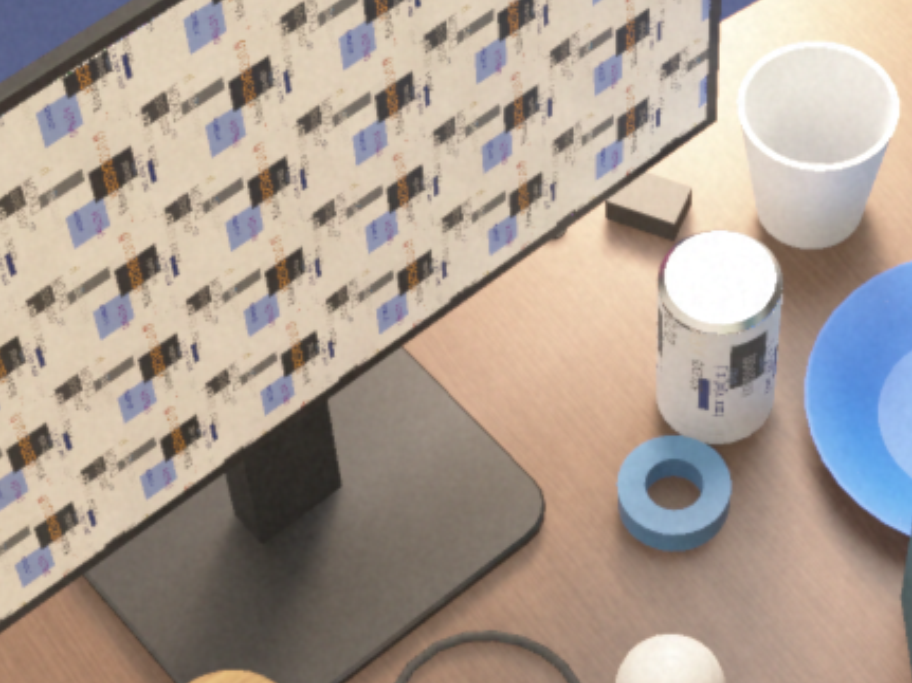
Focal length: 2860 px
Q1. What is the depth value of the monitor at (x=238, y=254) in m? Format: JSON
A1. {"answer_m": 1.32}

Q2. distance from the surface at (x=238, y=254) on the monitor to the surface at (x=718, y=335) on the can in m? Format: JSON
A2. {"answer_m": 0.29}

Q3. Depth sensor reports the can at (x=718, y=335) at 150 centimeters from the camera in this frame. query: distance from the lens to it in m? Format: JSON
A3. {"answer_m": 1.5}

